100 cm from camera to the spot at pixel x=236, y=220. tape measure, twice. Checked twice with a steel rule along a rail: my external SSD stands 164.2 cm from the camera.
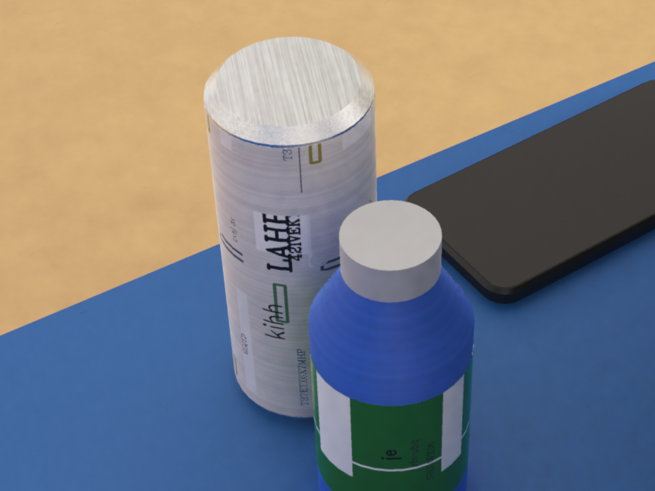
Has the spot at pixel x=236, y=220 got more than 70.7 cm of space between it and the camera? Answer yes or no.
yes
